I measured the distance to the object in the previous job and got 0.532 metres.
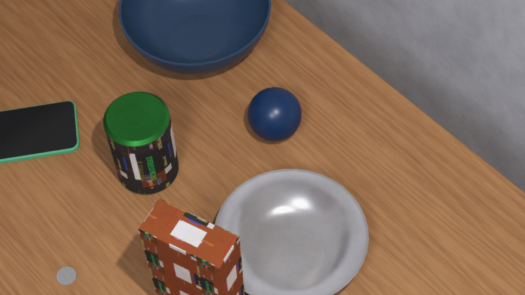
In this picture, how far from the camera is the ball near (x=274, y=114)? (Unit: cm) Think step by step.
Physical size ≈ 6.3 cm
Opposite edges: (247, 114), (301, 114)
Apparent size = 301 - 247 = 54 px
Focal length ≈ 930 px
Distance from the camera = focal length × physical size / apparent size = 930 × 6.3 / 54 = 108.5 cm
